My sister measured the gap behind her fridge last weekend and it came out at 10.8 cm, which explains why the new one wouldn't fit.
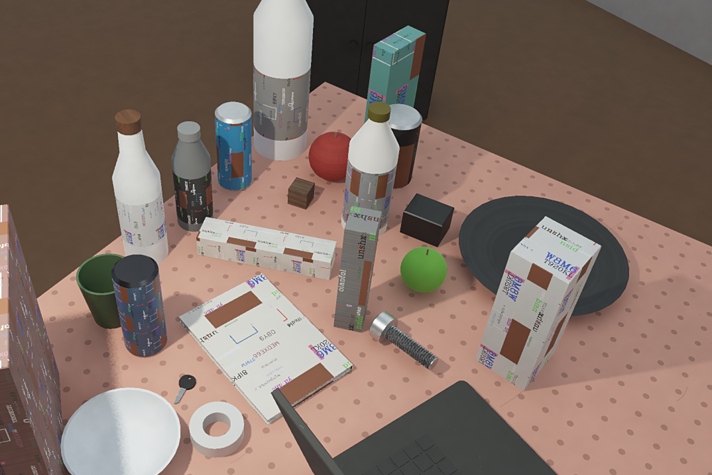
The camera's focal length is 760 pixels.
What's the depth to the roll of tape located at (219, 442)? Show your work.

Real span ≈ 6.0 cm
Endpoints: (189, 429), (243, 429)
Span in pixels = 243 - 189 = 54 px
Distance from the camera = focal length · real span / span in pixels = 760 · 6.0 / 54 = 84.4 cm
